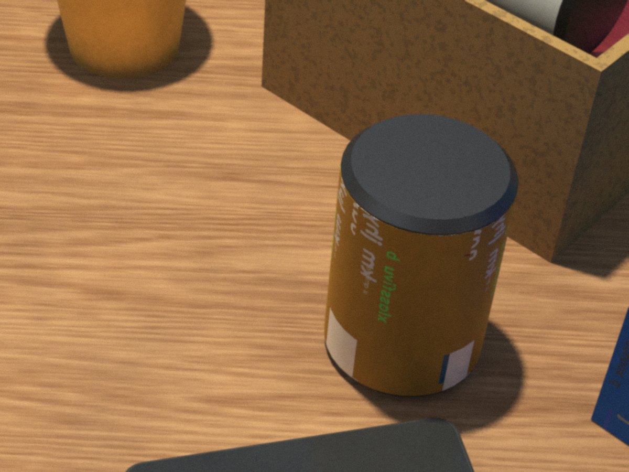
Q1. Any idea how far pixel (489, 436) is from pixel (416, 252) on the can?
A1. 105 millimetres

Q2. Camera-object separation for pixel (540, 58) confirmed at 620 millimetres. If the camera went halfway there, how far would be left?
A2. 310 millimetres

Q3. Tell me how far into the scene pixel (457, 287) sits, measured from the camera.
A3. 563 millimetres

